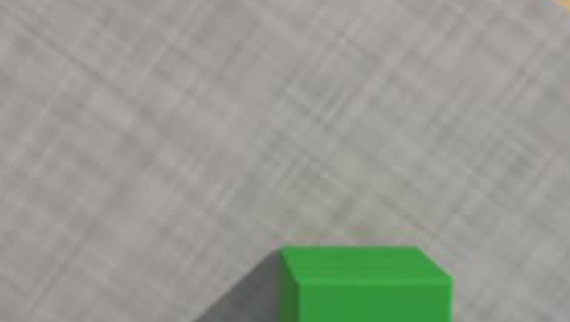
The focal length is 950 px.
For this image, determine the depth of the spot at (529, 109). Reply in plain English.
9.1 inches from the camera.
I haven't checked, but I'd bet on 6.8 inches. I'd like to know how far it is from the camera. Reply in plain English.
About 9.1 inches.
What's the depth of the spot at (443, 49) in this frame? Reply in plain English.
Maybe 8.9 inches.
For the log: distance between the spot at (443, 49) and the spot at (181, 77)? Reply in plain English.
I get 2.4 inches.
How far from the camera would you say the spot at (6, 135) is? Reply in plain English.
I'd estimate 8.6 inches.
